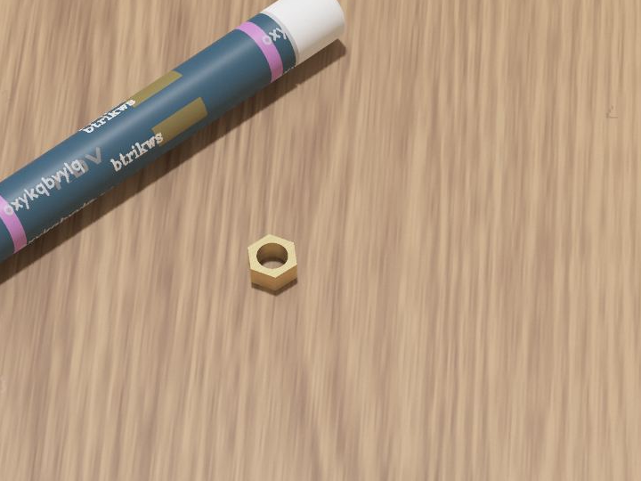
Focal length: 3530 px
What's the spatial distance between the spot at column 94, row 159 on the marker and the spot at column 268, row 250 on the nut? 4.1 centimeters.
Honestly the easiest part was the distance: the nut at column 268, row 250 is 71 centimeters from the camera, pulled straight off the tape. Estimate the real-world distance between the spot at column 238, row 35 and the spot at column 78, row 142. 4.2 centimeters.
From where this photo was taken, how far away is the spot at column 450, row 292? 70.7 centimeters.
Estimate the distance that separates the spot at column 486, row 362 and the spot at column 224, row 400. 5.2 centimeters.
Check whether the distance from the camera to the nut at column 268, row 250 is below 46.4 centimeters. No.
